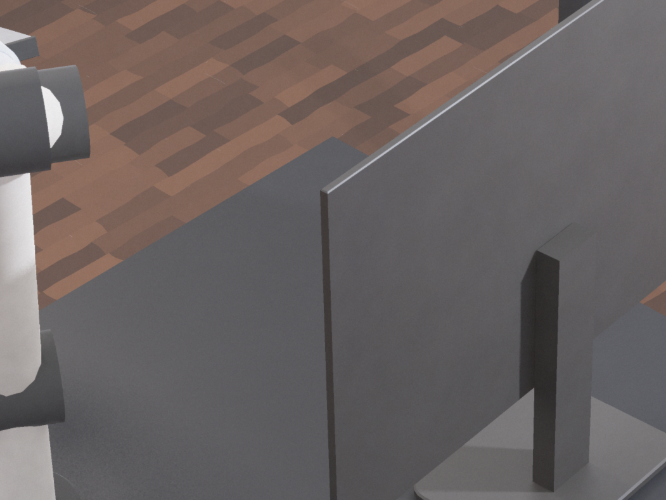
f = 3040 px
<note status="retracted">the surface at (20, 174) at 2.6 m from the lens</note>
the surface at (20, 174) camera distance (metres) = 2.5
